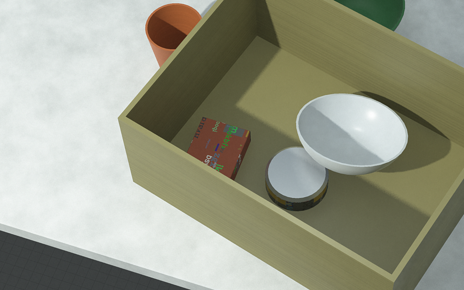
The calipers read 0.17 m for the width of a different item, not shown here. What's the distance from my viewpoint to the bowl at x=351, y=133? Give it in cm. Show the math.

Physical span ≈ 14.6 cm
Edge pixels: (298, 134), (407, 134)
Apparent span = 407 - 298 = 109 px
Focal length ≈ 1190 px
Distance from the camera = focal length · physical span / apparent span = 1190 · 14.6 / 109 = 159.4 cm
